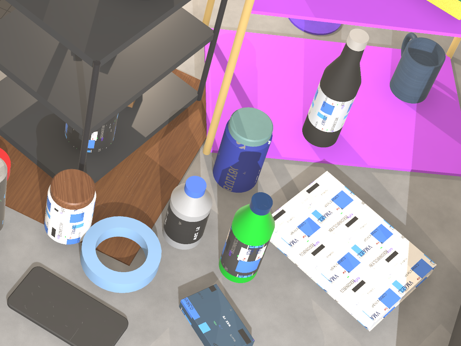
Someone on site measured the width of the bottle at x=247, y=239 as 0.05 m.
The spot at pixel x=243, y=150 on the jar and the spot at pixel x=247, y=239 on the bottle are 0.14 m apart.
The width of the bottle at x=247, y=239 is 0.05 m.
